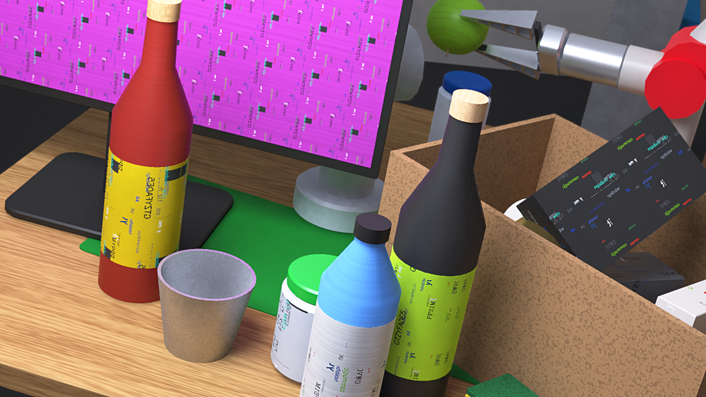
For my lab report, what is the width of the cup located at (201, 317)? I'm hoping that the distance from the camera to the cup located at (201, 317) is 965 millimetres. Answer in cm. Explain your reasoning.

Depth ≈ 109.2 cm
Edge pixels: (161, 309), (248, 301)
Apparent size = √((248 - 161)² + (309 - 301)²) = 87 px
Focal length ≈ 1200 px
True size = depth · apparent size / focal length = 109.2 · 87 / 1200 = 7.9 cm
